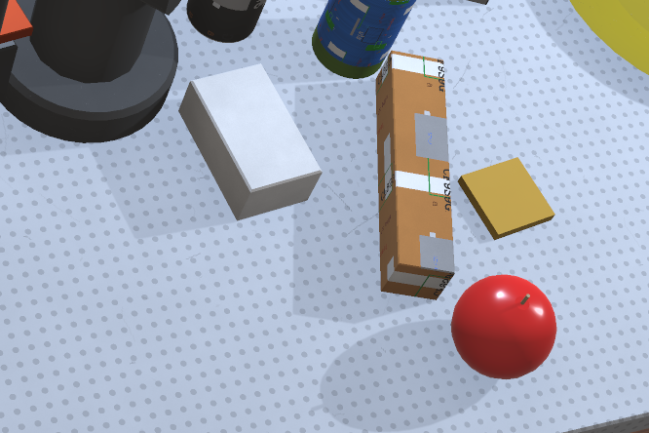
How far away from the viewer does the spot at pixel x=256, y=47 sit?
1.278 m.
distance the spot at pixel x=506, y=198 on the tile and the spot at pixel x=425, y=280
0.116 m.
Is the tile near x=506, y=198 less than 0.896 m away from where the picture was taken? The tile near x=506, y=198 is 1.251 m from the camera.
No.
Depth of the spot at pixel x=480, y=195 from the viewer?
1.245 m.
